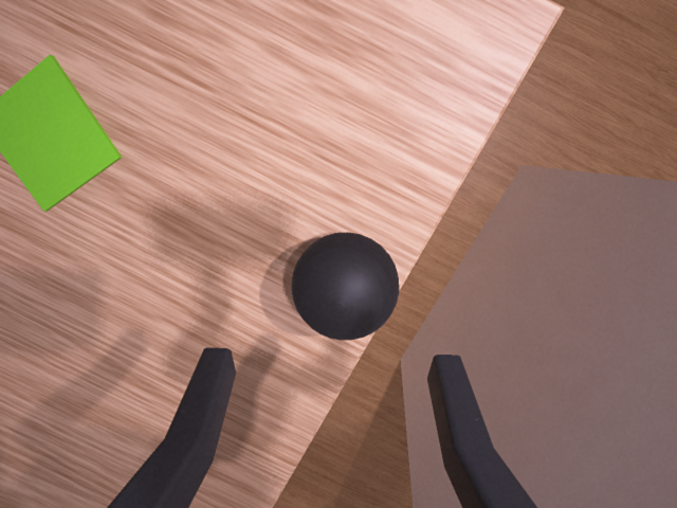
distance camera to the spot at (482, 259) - 869 mm.
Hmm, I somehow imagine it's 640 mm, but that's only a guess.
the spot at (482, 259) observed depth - 869 mm.
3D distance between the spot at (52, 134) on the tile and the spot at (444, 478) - 646 mm.
